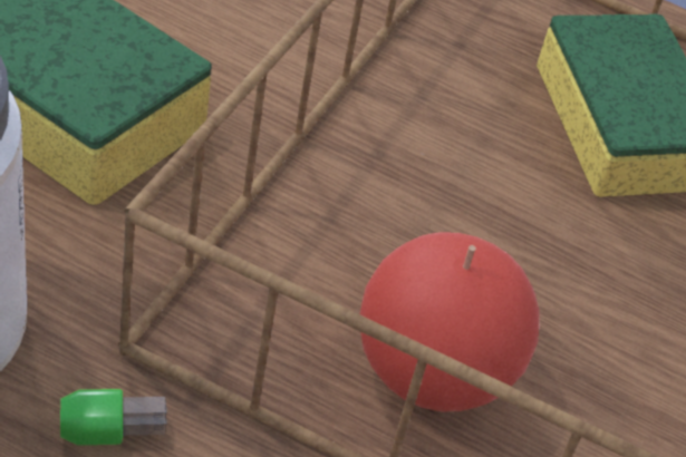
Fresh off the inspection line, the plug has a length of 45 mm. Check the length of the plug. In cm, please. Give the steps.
Real size ≈ 4.5 cm (your figure)
No estimate is needed, so the answer is 4.5 cm.
